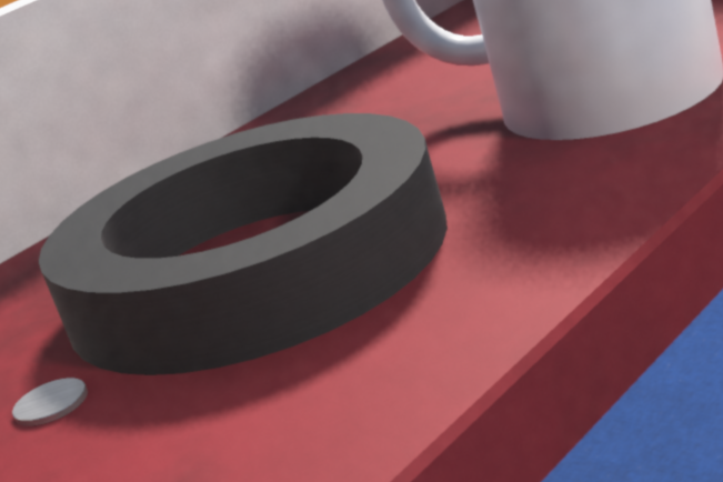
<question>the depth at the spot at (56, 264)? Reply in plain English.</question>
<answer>Roughly 36.2 cm from the viewpoint.</answer>
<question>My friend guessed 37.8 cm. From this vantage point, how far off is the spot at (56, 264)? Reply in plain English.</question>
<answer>Roughly 36.2 cm.</answer>
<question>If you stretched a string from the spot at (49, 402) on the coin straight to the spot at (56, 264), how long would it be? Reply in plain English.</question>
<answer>My estimate is 4.2 cm.</answer>
